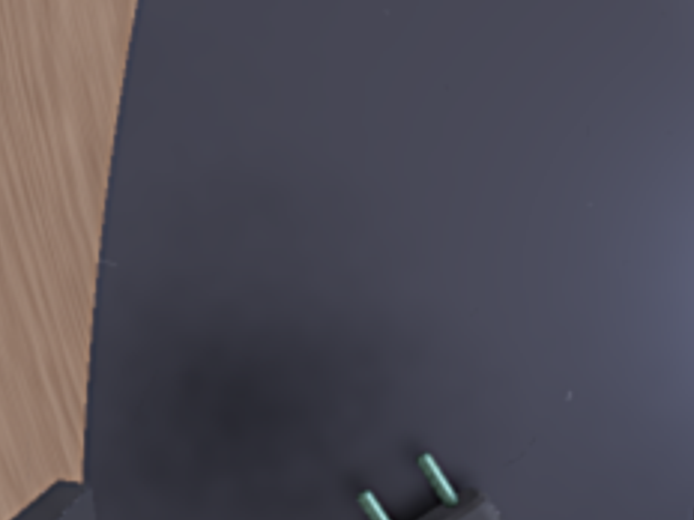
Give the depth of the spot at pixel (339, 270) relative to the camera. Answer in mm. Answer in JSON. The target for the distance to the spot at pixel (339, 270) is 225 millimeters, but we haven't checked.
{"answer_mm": 235}
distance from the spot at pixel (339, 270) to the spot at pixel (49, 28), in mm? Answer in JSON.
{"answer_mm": 109}
